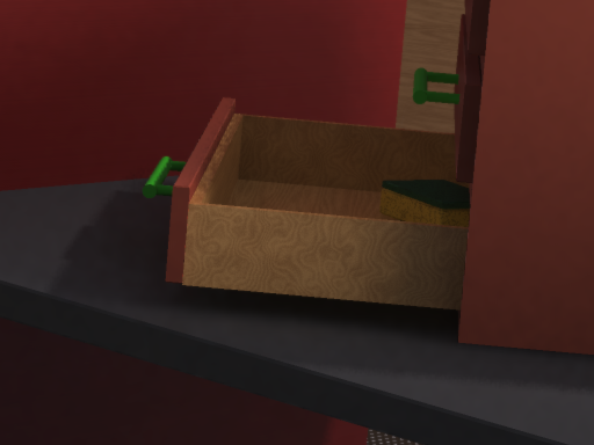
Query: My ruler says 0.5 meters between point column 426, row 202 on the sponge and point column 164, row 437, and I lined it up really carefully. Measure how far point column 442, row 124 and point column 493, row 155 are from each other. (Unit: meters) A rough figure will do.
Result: I get 3.4 meters.
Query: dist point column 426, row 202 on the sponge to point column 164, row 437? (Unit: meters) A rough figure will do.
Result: It comes to 0.5 meters.
